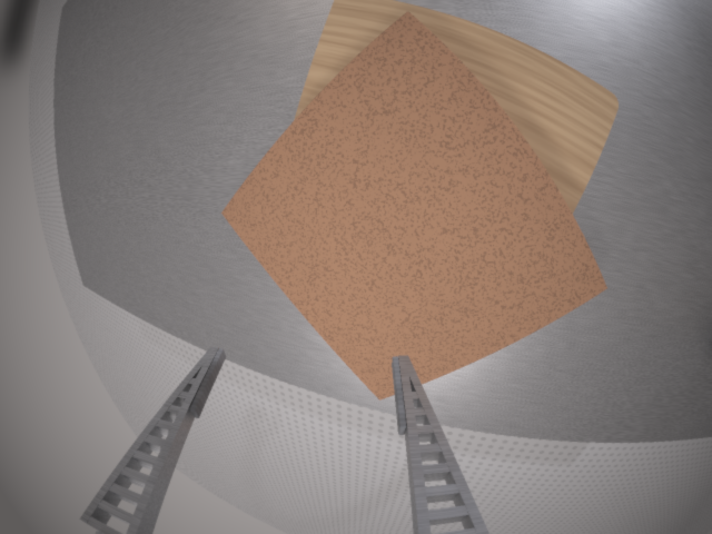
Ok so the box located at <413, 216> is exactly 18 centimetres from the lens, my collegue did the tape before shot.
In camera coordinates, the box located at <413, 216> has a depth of 18 centimetres.
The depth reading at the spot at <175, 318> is 37.2 centimetres.
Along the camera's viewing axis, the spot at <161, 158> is 27.2 centimetres out.
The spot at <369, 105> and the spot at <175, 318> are 37.4 centimetres apart.
